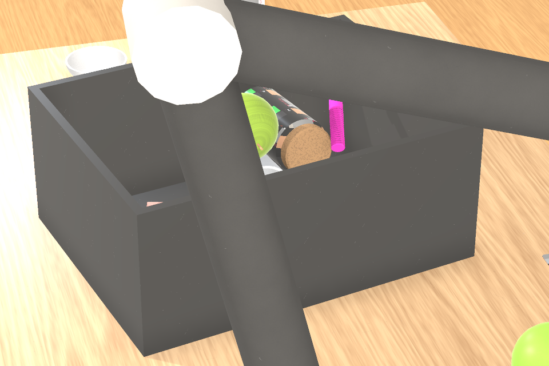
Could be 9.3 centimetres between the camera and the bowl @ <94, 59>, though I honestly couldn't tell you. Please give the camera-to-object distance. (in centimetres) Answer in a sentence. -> In camera coordinates, the bowl @ <94, 59> has a depth of 224.5 cm.
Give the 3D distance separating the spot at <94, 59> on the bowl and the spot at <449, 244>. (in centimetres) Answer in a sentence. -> The segment joining the spot at <94, 59> on the bowl and the spot at <449, 244> has a length of 64.4 cm.
